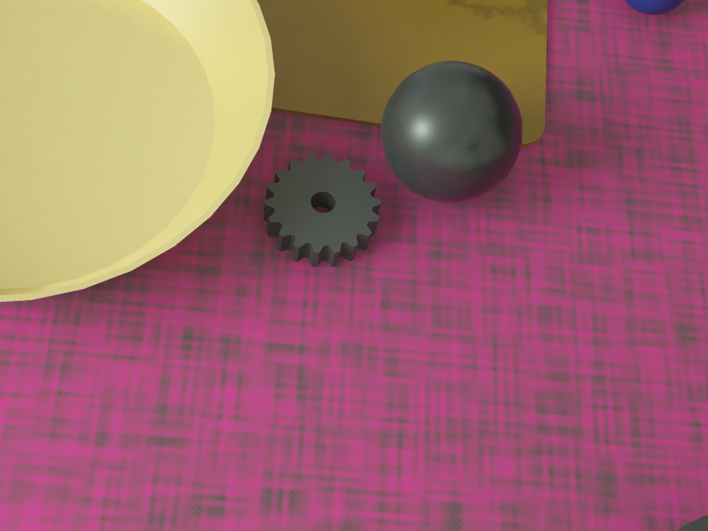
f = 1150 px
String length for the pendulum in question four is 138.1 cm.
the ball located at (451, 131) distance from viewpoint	51.1 cm
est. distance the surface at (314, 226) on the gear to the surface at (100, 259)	9.9 cm
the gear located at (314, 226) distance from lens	53.7 cm
